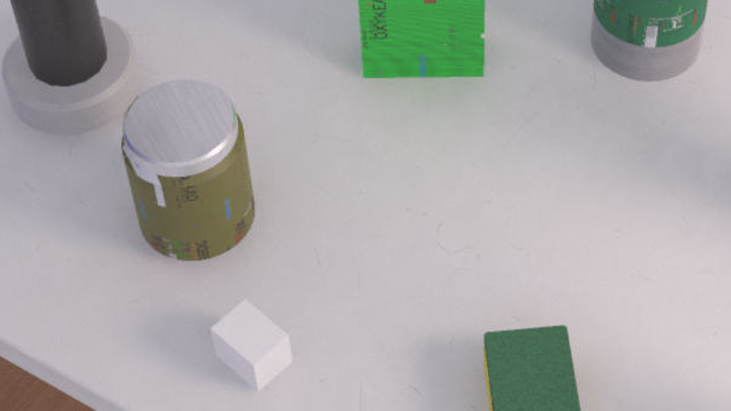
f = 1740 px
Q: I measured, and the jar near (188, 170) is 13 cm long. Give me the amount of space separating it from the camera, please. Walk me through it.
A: Real span = 13.0 cm (given)
Endpoints: (170, 80), (206, 258)
Span in pixels = √((206 - 170)² + (258 - 80)²) = 182 px
Distance = focal length · real span / span in pixels = 1740 · 13.0 / 182 = 124.3 cm
